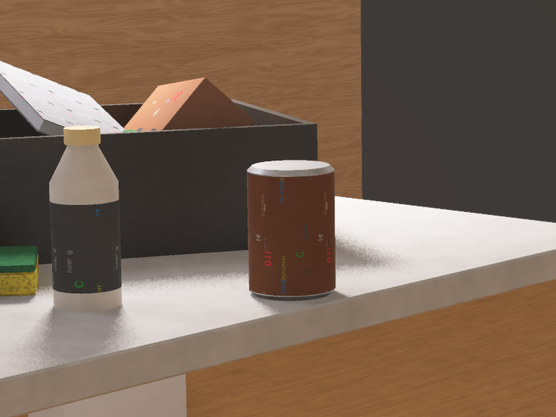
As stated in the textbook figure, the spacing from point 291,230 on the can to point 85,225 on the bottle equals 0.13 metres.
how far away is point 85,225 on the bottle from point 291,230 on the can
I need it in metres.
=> 0.13
